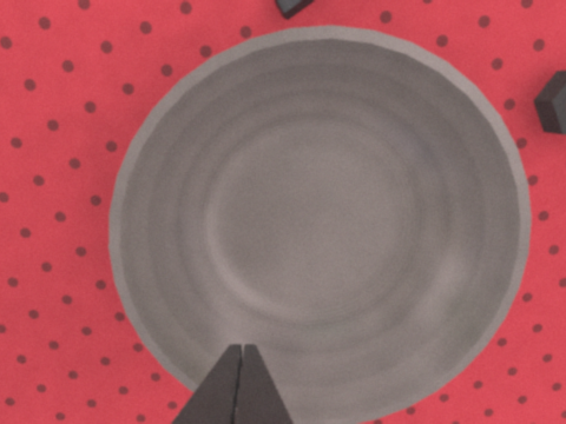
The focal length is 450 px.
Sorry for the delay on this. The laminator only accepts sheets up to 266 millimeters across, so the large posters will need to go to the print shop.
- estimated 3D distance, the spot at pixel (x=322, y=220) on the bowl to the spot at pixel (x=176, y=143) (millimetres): 54
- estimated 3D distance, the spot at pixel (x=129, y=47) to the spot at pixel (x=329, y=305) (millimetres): 107
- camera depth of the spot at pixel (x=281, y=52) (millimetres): 113
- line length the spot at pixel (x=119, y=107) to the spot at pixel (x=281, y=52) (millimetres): 59
